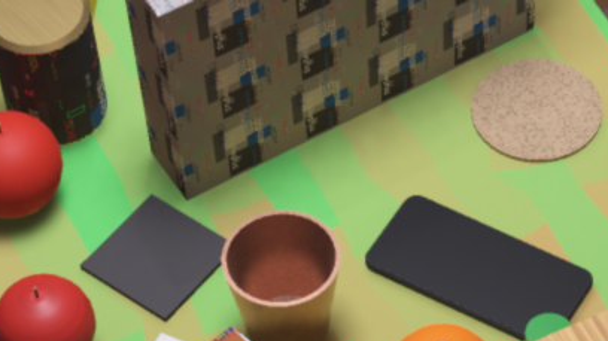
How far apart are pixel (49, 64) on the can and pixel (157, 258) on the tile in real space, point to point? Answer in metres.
0.15
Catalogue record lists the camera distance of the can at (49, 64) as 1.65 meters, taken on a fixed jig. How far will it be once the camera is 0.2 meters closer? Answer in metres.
1.45
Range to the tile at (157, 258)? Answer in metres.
1.66
